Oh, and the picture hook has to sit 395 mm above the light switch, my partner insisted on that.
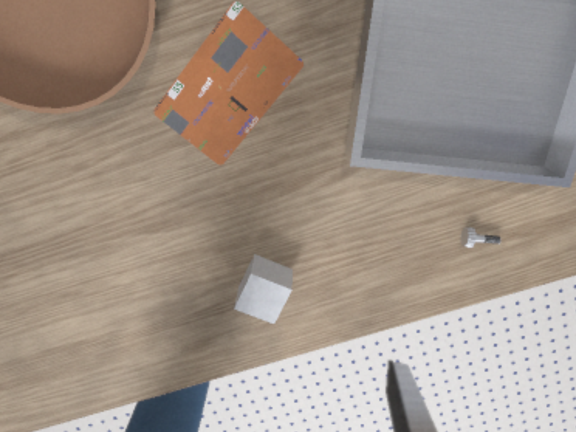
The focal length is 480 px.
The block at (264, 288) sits 324 mm from the camera.
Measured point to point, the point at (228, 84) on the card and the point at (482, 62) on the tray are 158 mm apart.
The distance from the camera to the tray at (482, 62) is 295 mm.
